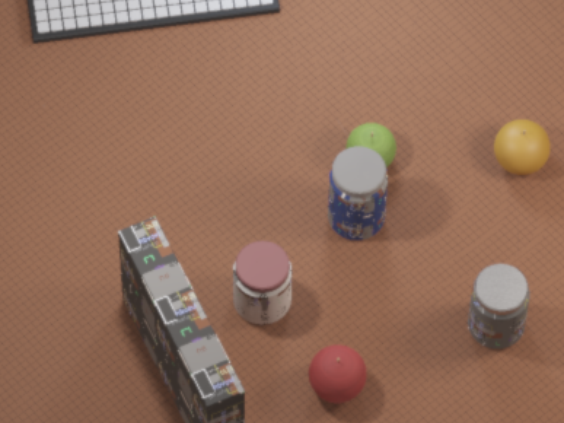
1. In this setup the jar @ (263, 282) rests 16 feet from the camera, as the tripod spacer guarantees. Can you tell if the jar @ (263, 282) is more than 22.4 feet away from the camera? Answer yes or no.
no
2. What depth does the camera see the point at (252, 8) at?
17.1 feet
